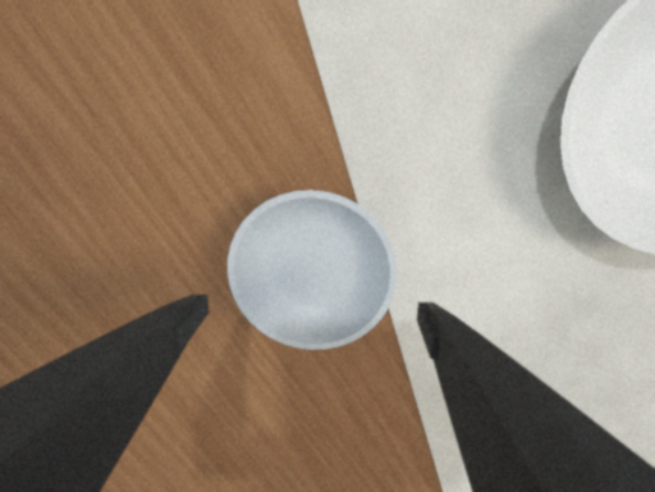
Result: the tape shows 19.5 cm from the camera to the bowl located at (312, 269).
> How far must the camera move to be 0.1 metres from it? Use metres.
0.095 metres.
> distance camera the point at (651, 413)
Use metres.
0.211 metres.
